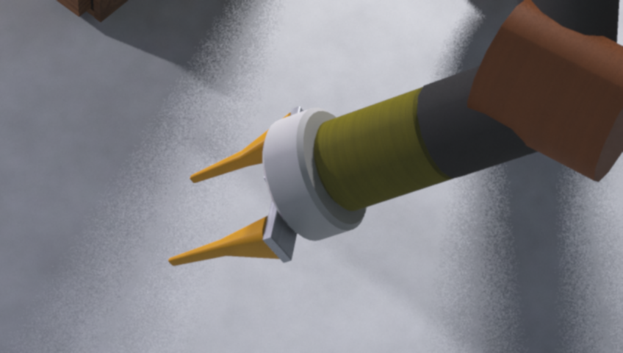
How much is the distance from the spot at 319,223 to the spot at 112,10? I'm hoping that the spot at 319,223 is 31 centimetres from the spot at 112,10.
41.8 centimetres

